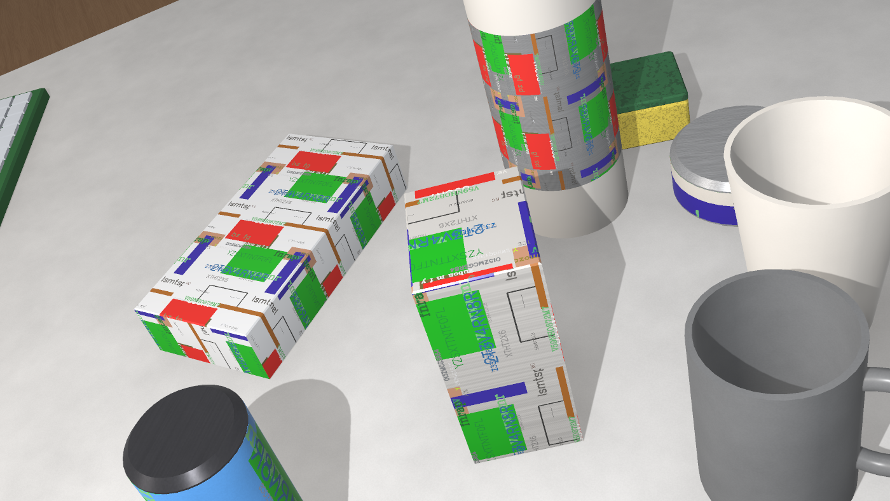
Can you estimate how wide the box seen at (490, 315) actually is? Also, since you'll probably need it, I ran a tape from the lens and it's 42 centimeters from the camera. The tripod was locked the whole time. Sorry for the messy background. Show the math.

Depth ≈ 42.0 cm, as given
Endpoints: (426, 332), (550, 303)
Size in pixels = √((550 - 426)² + (332 - 303)²) = 127 px
Focal length ≈ 950 px
True size = depth × size in pixels / focal length = 42.0 × 127 / 950 = 5.6 cm
